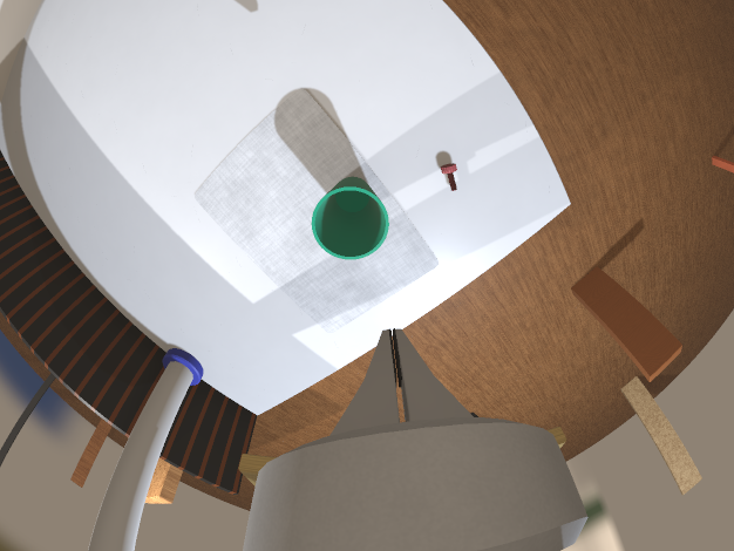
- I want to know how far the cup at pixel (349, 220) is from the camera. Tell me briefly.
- The cup at pixel (349, 220) has a depth from the camera of 32.7 cm.
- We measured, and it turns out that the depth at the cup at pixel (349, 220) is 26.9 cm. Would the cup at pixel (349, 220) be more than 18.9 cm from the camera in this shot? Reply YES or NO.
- YES
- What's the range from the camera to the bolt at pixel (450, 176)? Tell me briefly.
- Relative to the camera, the bolt at pixel (450, 176) sits at a depth of 26.5 cm.
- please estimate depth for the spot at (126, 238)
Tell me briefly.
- The camera is separated from the spot at (126, 238) by 29.1 cm.
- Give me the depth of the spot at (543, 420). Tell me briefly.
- Measured from the camera, the spot at (543, 420) is 159.6 cm away.
